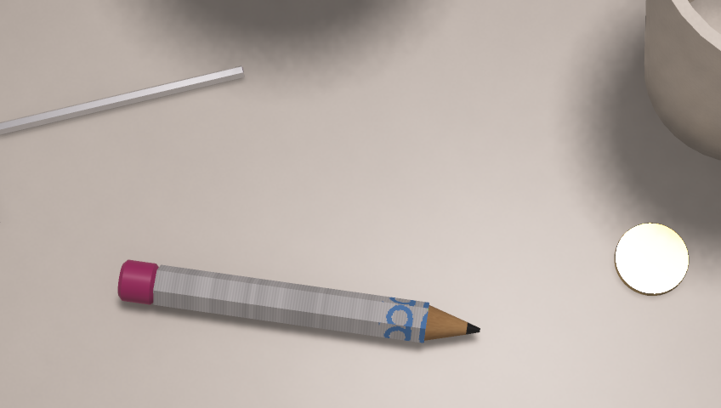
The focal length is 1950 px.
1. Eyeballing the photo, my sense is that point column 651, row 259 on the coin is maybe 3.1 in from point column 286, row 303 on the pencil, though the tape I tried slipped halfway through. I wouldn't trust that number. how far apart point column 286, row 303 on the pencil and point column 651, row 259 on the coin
3.7 in.
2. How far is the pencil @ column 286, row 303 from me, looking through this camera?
19.1 in.
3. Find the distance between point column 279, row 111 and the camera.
20.1 in.
